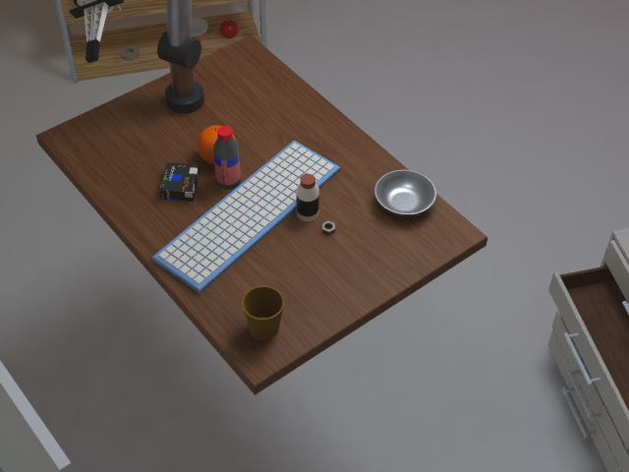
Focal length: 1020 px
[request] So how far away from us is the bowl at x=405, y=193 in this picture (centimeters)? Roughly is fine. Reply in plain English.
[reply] Relative to the camera, the bowl at x=405, y=193 sits at a depth of 213 cm.
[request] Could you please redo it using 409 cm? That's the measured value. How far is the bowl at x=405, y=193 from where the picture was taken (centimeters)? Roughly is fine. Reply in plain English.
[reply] The bowl at x=405, y=193 sits 409 cm from the camera.
